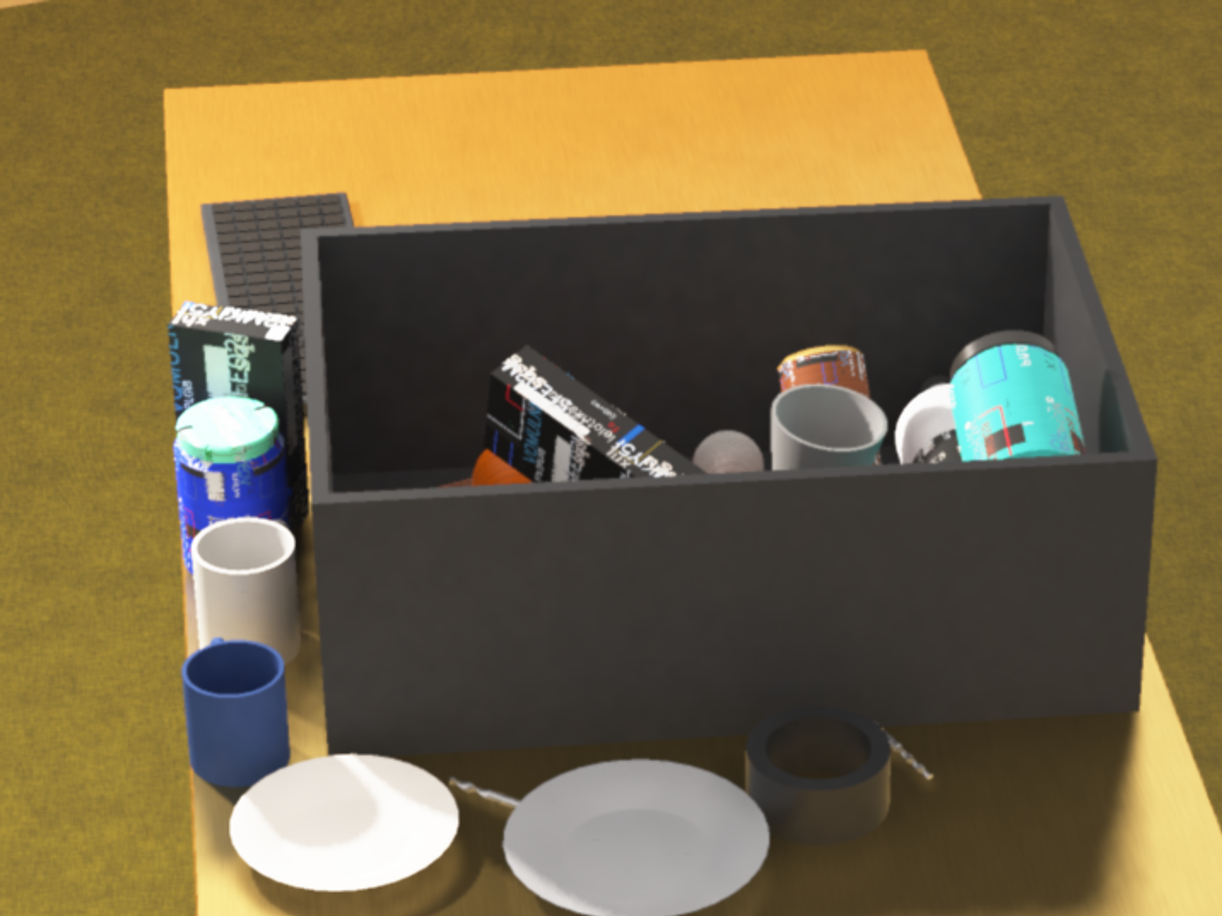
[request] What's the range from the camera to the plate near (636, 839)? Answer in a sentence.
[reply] Relative to the camera, the plate near (636, 839) sits at a depth of 2.92 metres.
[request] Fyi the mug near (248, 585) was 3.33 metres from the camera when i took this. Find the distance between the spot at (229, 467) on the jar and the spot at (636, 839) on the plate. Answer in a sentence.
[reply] From the spot at (229, 467) on the jar to the spot at (636, 839) on the plate it is 0.51 metres.
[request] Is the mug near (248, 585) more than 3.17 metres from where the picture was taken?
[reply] yes
